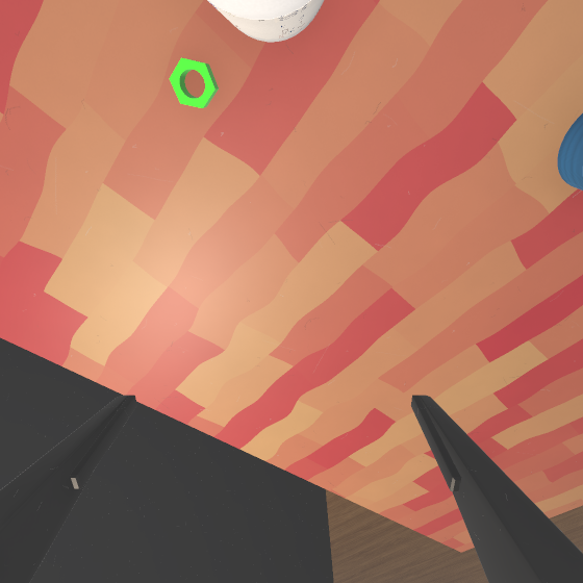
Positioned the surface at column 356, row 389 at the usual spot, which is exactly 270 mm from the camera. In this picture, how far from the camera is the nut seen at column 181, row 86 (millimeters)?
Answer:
That's 152 mm.
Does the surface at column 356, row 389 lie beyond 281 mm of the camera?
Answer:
no
